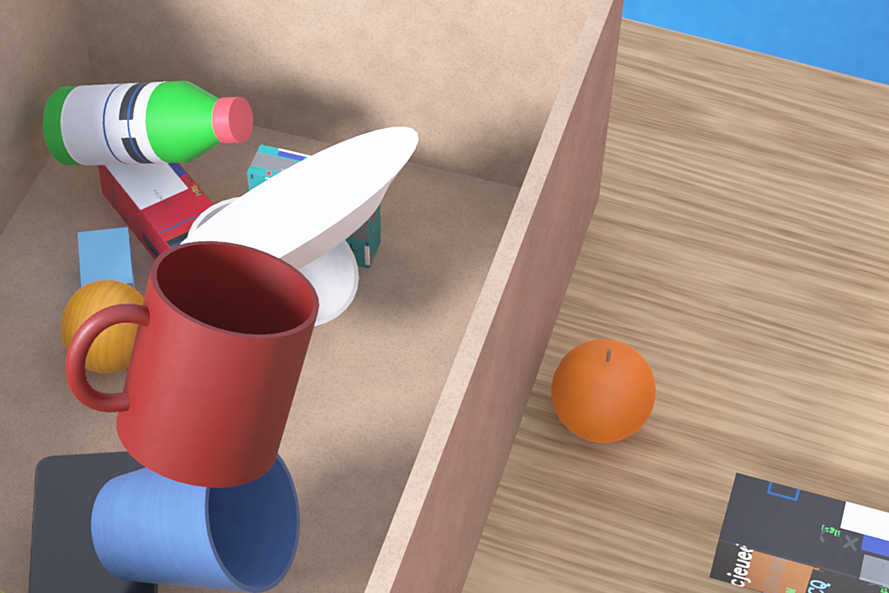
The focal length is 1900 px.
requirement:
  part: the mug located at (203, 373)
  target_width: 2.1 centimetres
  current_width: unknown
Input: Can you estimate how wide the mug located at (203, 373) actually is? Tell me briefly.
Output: That'd be about 11.5 centimetres.
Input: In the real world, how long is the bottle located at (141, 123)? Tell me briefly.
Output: My estimate is 14.8 centimetres.
